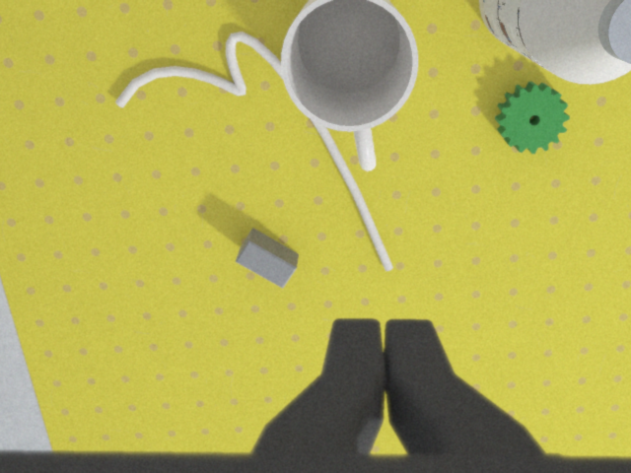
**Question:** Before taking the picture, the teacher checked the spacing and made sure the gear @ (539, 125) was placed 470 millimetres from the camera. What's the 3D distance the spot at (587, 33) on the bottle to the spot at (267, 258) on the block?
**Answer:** Straight line: 277 millimetres.

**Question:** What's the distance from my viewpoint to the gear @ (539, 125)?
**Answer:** The answer is 470 millimetres.

